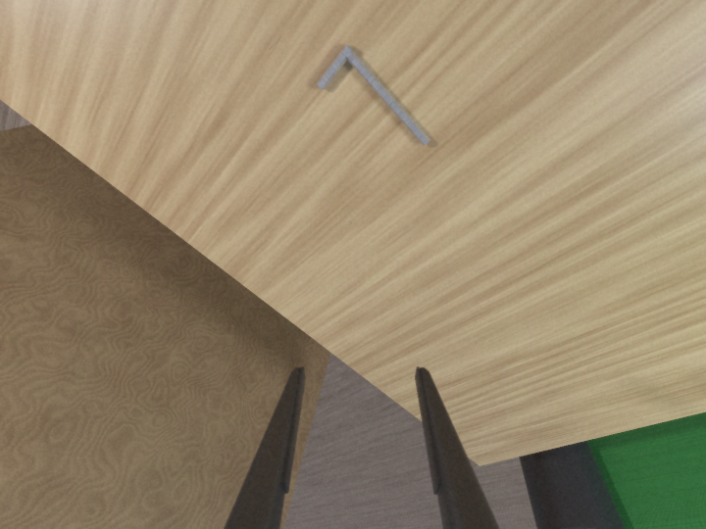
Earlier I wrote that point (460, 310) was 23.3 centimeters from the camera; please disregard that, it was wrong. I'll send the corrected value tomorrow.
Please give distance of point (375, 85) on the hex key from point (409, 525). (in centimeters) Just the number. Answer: 293.1
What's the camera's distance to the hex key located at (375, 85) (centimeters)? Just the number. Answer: 15
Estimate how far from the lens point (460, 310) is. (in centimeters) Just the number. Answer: 22.2
